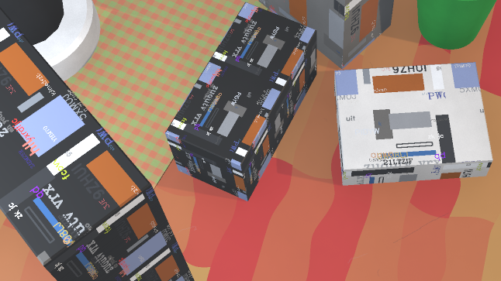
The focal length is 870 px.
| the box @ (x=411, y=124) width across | 4.6 inches |
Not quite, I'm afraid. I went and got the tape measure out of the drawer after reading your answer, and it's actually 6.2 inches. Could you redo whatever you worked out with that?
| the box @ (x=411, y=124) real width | 6.2 inches |
